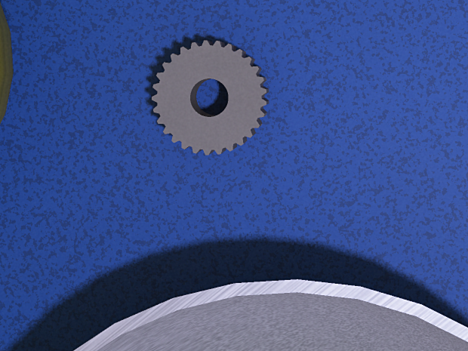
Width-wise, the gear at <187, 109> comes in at 0.028 meters.
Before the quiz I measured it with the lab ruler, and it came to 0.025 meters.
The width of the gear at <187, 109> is 0.025 meters.
